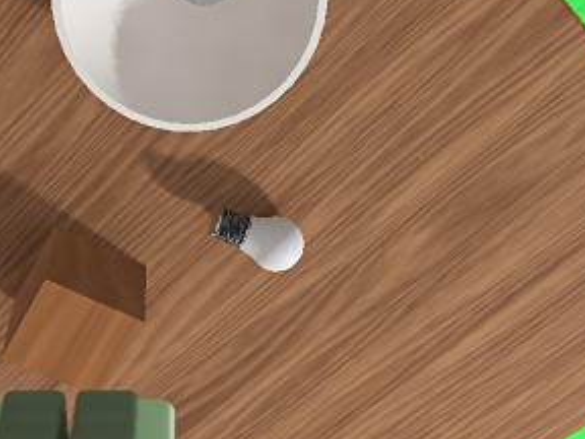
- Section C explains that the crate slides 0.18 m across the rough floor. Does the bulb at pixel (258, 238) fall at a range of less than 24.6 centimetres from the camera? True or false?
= false
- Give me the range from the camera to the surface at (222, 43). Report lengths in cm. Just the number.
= 36.5
